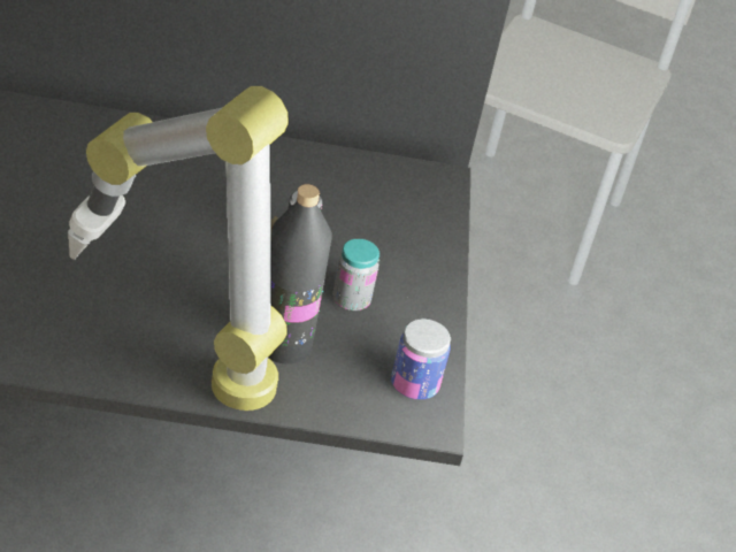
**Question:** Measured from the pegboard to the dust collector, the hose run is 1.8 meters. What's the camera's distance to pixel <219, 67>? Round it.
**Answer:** About 2.7 meters.

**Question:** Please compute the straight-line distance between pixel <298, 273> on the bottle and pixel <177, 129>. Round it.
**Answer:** About 0.3 meters.

